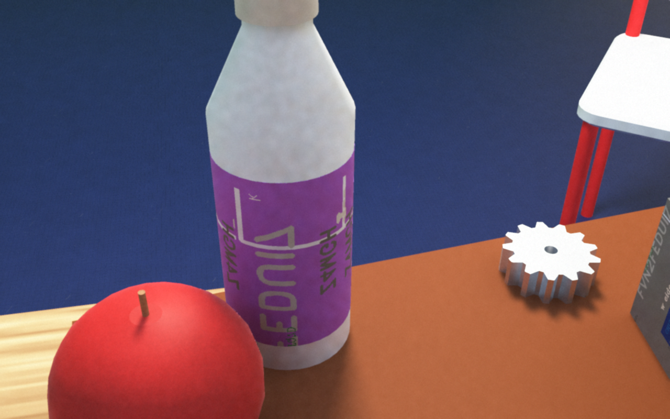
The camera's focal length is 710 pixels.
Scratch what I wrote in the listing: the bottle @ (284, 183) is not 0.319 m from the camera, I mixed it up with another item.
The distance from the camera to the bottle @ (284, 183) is 0.265 m.
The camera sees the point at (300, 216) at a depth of 0.274 m.
